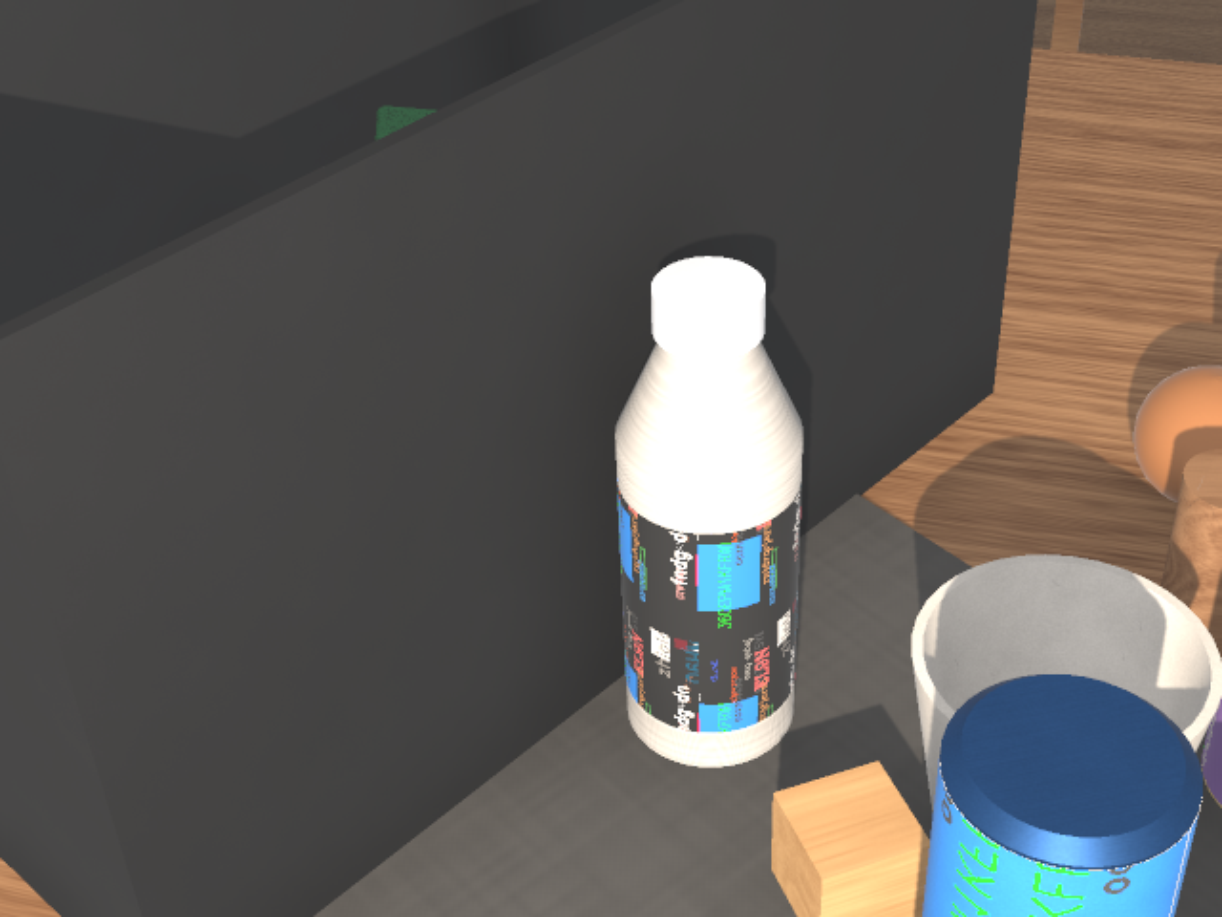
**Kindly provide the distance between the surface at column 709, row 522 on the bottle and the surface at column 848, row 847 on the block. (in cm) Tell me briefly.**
Approximately 9.4 centimetres.

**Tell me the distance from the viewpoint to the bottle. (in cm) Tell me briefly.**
Close to 49.7 centimetres.

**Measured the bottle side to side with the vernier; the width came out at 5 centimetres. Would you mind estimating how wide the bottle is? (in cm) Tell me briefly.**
5 centimetres

